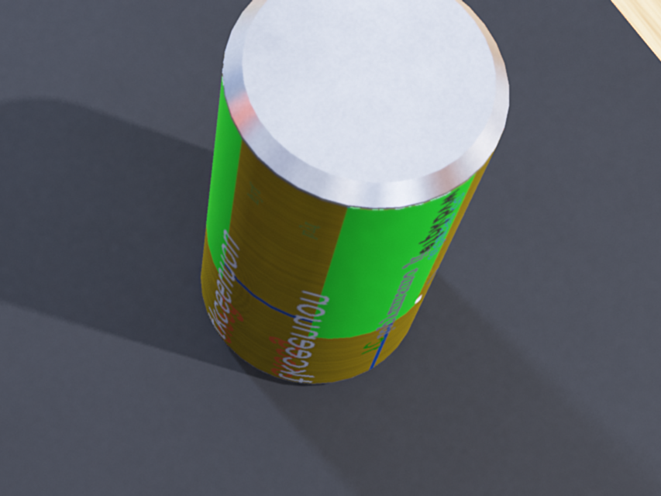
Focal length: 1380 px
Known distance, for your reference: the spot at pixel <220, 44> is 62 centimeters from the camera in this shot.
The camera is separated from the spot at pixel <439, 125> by 42 centimeters.
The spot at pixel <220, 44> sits 62 centimeters from the camera.
